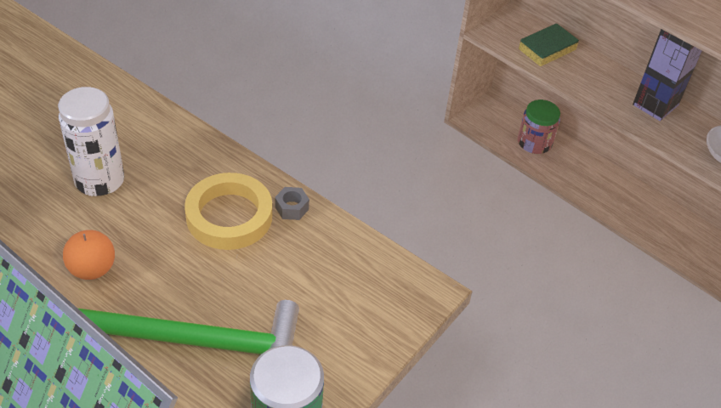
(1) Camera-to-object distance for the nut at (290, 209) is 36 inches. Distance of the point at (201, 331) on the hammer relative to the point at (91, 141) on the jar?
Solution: 8.2 inches
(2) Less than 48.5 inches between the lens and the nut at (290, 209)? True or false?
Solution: true
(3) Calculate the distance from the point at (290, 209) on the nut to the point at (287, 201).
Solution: 1.1 inches
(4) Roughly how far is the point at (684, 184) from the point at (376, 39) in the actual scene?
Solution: 27.1 inches
